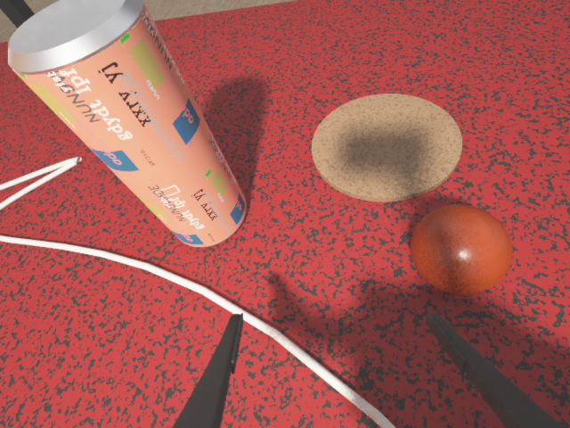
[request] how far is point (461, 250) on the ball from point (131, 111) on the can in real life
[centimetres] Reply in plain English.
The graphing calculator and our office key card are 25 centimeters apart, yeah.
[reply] A straight line from point (131, 111) on the can to point (461, 250) on the ball would be 14.5 centimeters long.
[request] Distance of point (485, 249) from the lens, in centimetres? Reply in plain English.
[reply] Seen from the camera, point (485, 249) lies at a depth of 13.3 centimeters.
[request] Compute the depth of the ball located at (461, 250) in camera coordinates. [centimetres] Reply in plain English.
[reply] The range from the camera to the ball located at (461, 250) is 13.5 centimeters.
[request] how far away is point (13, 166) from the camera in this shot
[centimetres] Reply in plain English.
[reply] Point (13, 166) is at a depth of 31 centimeters.
